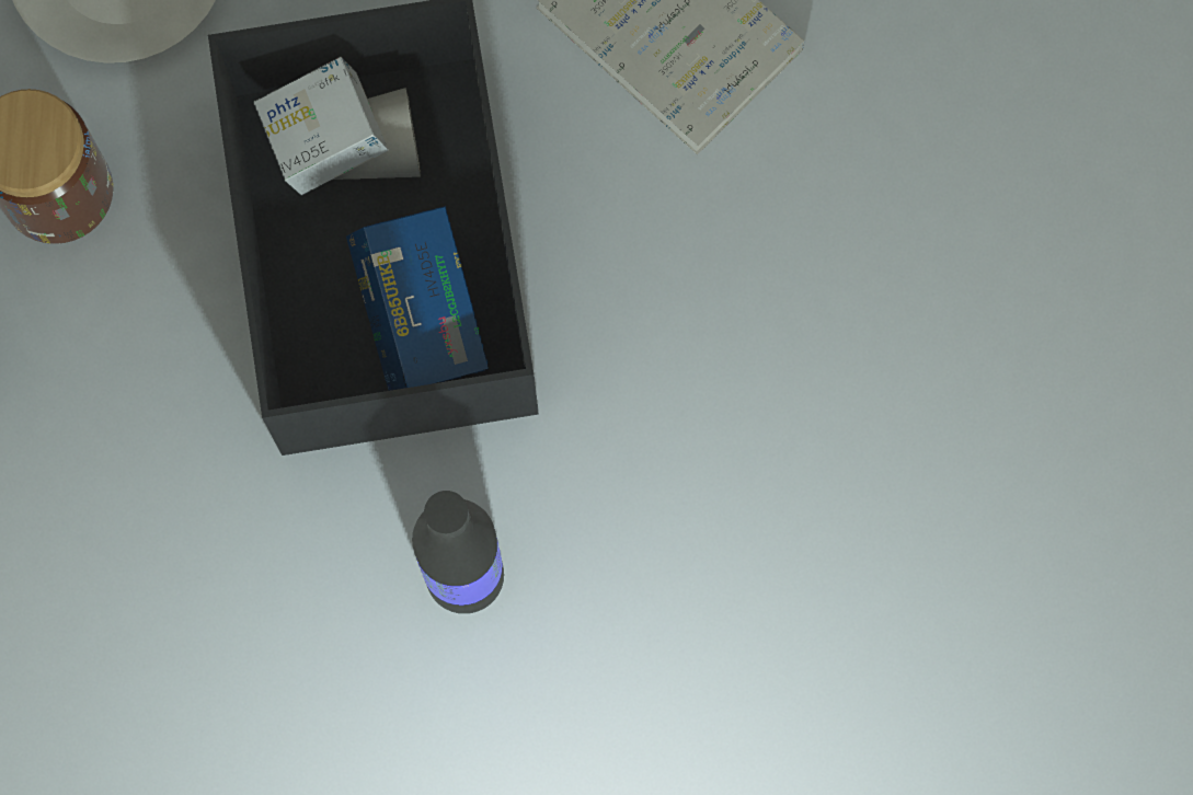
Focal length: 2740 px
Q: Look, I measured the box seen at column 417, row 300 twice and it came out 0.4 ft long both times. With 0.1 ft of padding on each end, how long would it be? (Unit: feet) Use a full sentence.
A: It works out to 0.6 ft.
